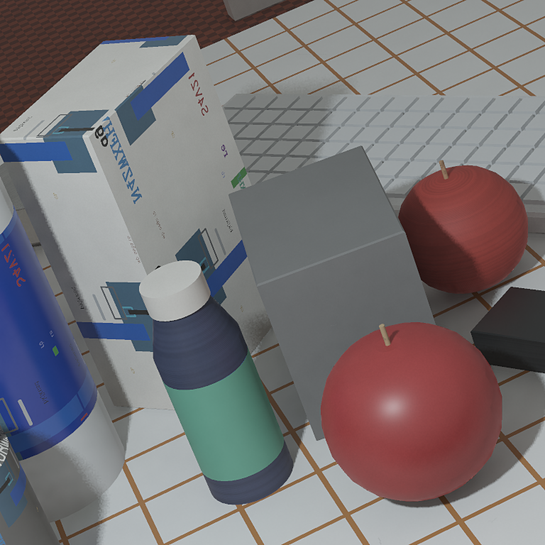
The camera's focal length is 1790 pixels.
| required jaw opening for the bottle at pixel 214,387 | 4 cm |
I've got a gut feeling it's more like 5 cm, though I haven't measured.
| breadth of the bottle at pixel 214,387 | 4 cm |
